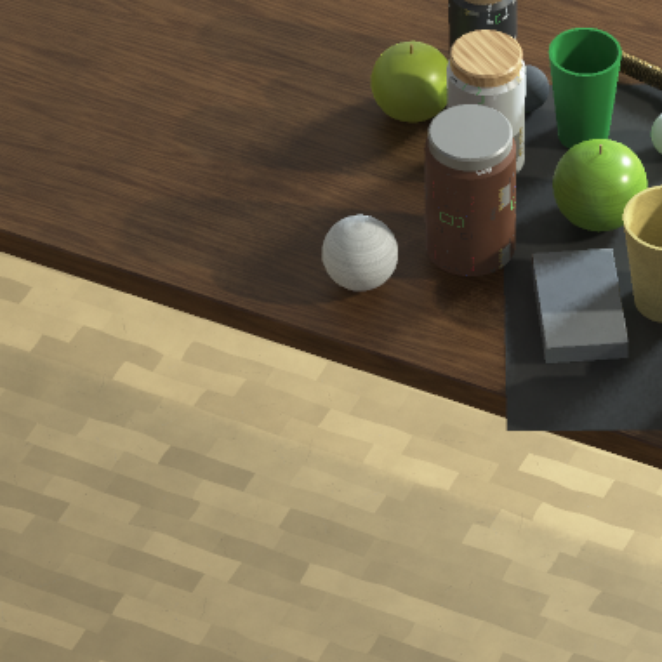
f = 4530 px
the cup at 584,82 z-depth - 4.05 m
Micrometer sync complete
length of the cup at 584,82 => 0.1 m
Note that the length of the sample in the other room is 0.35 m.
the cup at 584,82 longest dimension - 0.1 m
